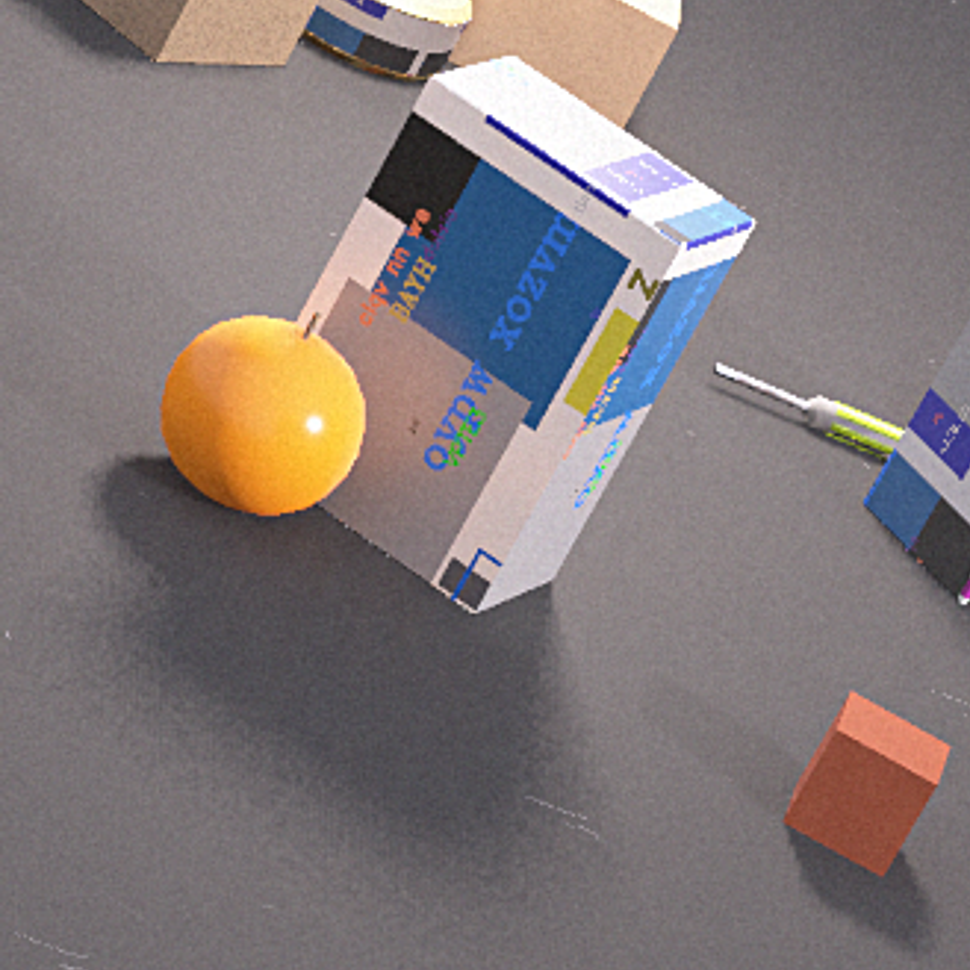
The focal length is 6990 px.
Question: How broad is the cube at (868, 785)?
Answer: ~0.04 m

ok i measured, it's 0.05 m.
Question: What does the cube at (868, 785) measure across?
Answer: 0.05 m

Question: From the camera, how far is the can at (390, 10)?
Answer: ~3.42 m

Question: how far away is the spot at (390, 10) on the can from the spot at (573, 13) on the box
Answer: ~0.12 m

